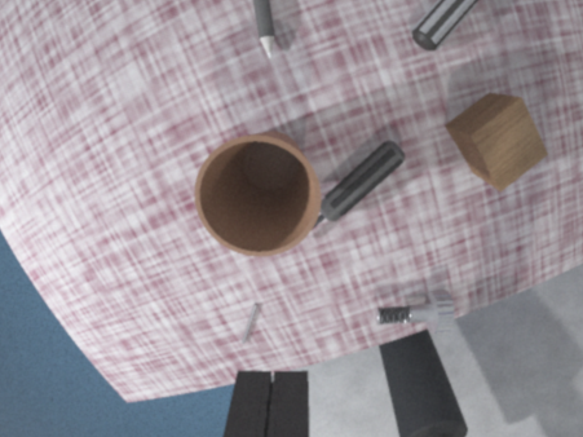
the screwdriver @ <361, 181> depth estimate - 244 mm
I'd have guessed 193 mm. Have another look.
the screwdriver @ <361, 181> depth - 244 mm
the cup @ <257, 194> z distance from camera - 253 mm
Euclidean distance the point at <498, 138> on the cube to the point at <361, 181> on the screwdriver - 99 mm
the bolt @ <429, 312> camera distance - 278 mm
